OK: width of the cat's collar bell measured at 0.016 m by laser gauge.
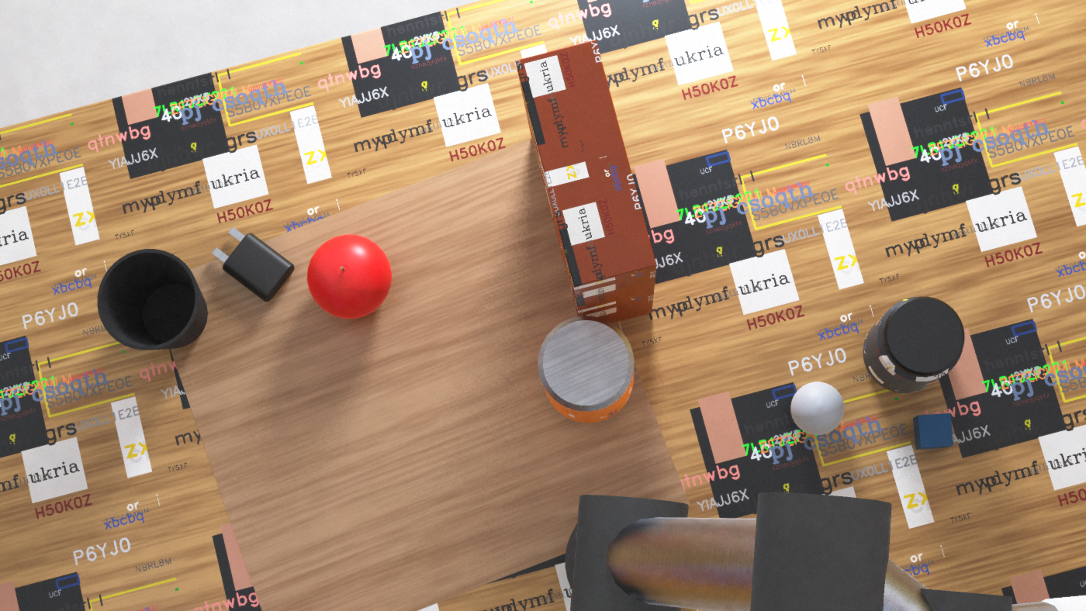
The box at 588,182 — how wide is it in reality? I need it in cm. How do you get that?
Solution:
Depth ≈ 128.4 cm
Endpoints: (547, 195), (632, 173)
Size in the image = √((632 − 547)² + (195 − 173)²) = 88 px
Focal length ≈ 1810 px
Physical size = depth × size in the image / focal length = 128.4 × 88 / 1810 = 6.2 cm
